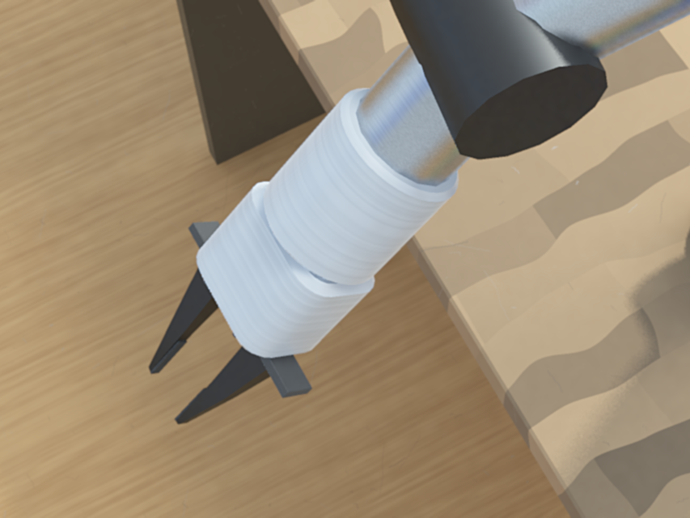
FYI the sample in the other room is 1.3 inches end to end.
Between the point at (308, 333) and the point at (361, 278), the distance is 1.8 inches.
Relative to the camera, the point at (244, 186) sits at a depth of 67.6 inches.
